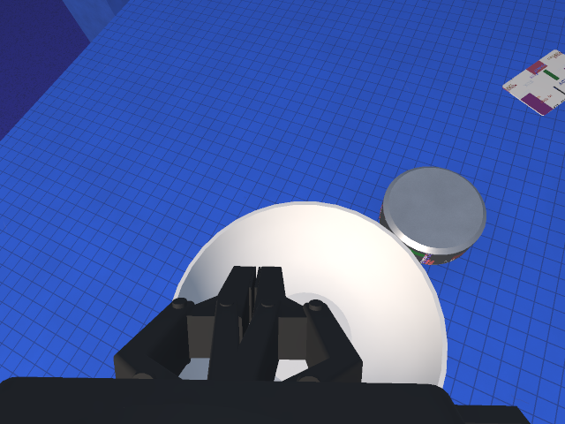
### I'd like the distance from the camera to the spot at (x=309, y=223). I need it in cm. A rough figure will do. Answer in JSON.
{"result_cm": 31}

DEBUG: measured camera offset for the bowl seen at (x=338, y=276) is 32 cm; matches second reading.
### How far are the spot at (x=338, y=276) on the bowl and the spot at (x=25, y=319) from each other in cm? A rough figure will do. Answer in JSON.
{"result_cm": 29}

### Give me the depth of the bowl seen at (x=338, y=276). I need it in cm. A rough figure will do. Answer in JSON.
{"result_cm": 32}

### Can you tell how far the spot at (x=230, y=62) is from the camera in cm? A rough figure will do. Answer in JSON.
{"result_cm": 47}

